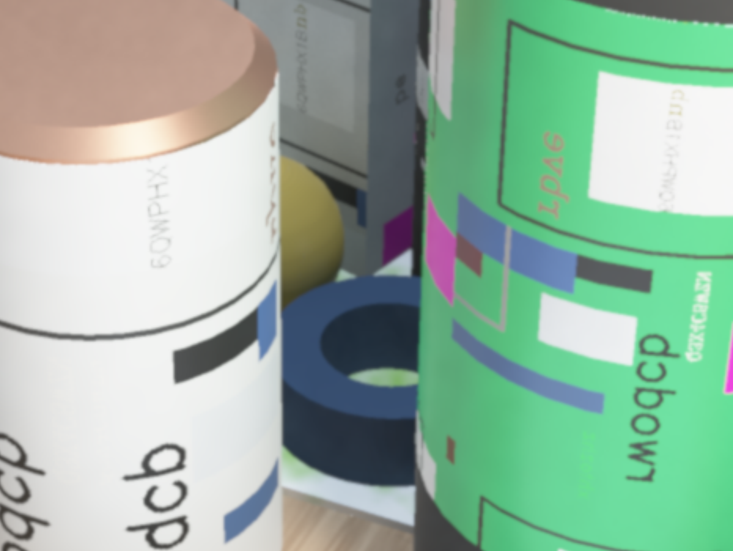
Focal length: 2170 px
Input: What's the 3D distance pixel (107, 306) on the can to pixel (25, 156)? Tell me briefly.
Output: Estimated: 3.2 cm.
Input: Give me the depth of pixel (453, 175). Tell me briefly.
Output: Around 36.6 cm.
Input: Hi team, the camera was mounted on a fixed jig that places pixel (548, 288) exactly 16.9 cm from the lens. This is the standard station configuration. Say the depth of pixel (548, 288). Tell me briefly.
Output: It's 16.9 cm.
